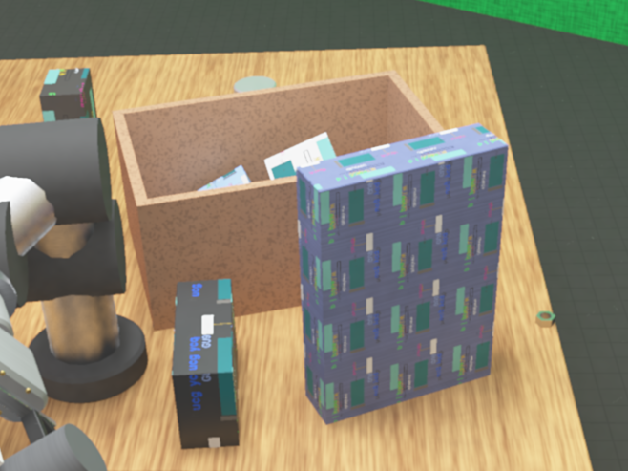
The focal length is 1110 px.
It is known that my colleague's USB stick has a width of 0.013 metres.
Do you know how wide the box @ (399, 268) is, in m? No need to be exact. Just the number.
0.21

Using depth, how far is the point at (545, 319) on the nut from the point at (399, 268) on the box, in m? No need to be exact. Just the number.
0.27

